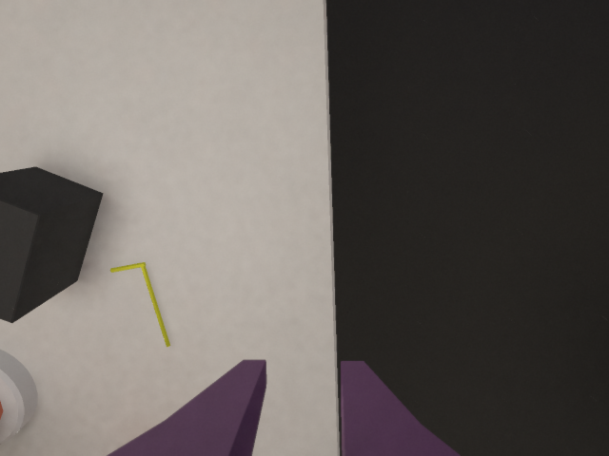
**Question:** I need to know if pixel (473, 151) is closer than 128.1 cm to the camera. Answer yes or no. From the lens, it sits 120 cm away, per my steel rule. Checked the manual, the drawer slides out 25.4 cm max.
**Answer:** yes

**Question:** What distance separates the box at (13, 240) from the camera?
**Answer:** about 27.5 cm

